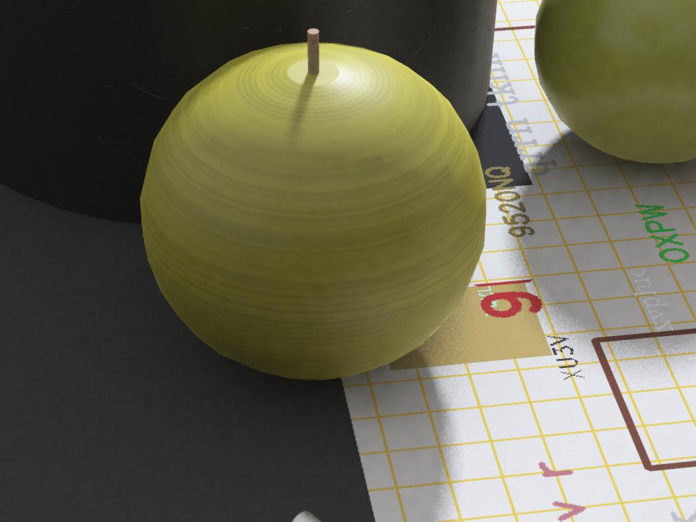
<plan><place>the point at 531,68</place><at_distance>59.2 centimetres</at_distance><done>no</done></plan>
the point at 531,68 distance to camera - 55.2 centimetres
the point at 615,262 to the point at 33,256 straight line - 14.9 centimetres
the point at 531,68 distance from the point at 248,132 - 17.8 centimetres
